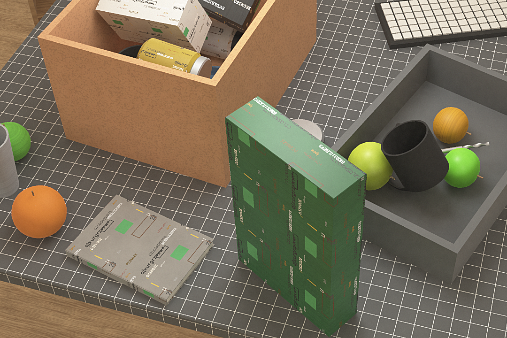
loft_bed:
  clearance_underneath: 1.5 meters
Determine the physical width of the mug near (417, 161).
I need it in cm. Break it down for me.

Depth ≈ 132.0 cm
Edges: (392, 168), (436, 142)
Size in the image = √((436 - 392)² + (168 - 142)²) = 51 px
Focal length ≈ 880 px
True size = depth · size in the image / focal length = 132.0 · 51 / 880 = 7.7 cm
